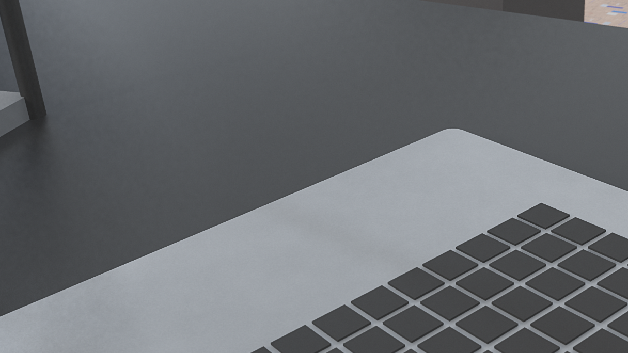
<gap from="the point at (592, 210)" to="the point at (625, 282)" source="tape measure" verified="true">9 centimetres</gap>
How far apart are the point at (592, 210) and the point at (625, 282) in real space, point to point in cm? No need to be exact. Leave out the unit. 9
